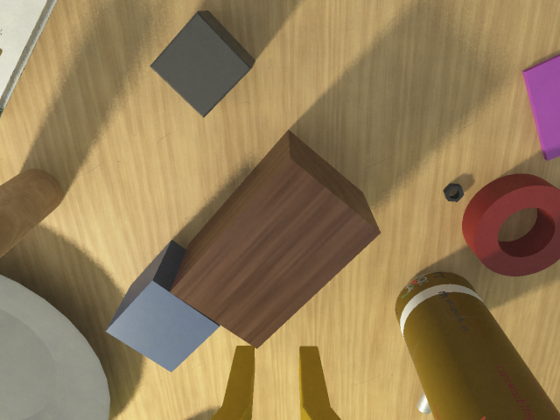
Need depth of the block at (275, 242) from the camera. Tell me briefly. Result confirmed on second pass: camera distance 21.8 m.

About 21.8 centimetres, going by the photo. Is 21.8 m a typo?

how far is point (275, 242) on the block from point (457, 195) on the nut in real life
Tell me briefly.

Around 11.8 centimetres.

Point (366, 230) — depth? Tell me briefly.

21.5 centimetres, roughly.

